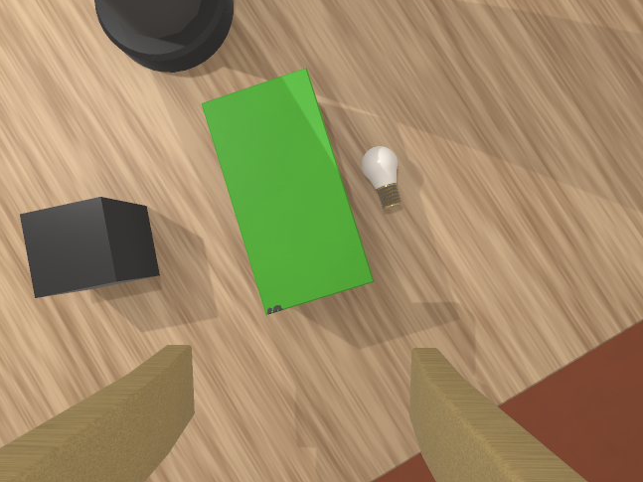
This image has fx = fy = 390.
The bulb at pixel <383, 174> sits 25 centimeters from the camera.
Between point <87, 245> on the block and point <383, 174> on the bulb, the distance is 18 centimeters.
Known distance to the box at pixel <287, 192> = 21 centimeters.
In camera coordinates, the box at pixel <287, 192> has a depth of 21 centimeters.
